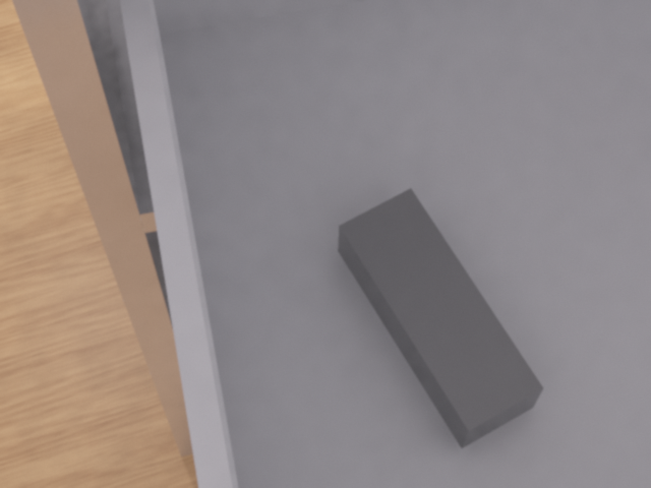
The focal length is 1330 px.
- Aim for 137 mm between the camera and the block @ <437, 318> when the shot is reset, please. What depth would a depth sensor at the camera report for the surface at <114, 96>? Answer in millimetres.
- 448 mm.
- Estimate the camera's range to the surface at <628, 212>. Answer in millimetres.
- 473 mm.
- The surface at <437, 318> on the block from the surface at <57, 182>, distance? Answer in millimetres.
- 471 mm.
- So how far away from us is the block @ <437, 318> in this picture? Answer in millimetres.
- 433 mm.
